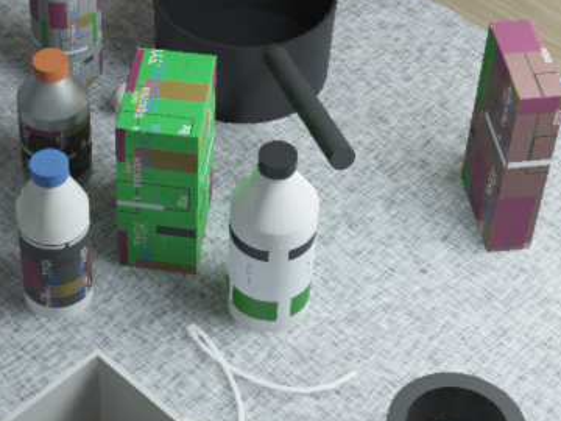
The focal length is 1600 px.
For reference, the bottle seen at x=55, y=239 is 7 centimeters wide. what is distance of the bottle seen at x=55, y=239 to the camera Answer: The bottle seen at x=55, y=239 sits 158 centimeters from the camera.
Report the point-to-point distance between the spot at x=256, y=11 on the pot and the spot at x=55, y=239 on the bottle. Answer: The direct distance between the spot at x=256, y=11 on the pot and the spot at x=55, y=239 on the bottle works out to 55 centimeters.
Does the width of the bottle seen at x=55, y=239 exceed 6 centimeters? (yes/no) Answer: Yes.
